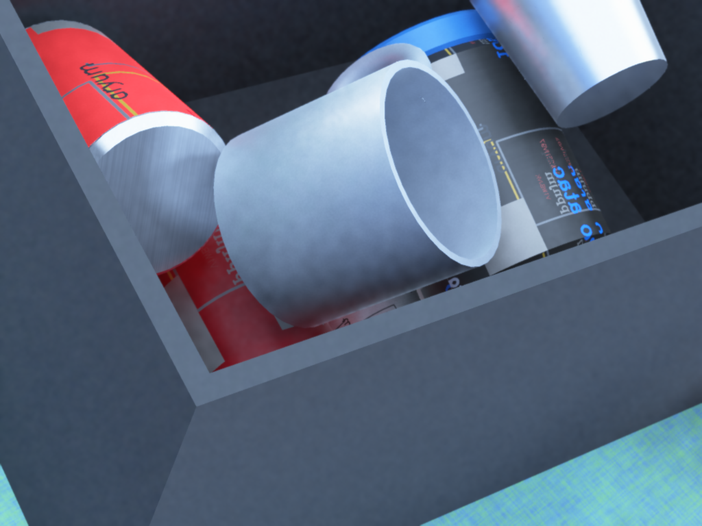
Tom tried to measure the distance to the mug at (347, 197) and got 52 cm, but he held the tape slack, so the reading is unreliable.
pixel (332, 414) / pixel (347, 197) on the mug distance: 9.6 cm
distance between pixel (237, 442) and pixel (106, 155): 15.3 cm
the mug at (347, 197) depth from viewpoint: 54.6 cm
